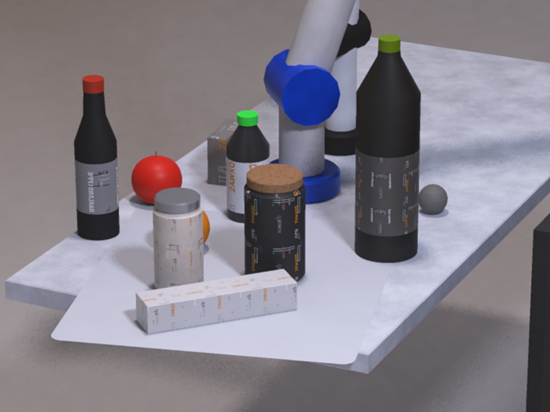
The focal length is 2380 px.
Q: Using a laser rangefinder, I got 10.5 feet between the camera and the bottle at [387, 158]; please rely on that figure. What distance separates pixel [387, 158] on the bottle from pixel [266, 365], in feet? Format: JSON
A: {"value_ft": 4}
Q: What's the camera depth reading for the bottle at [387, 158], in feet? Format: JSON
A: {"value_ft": 10.5}
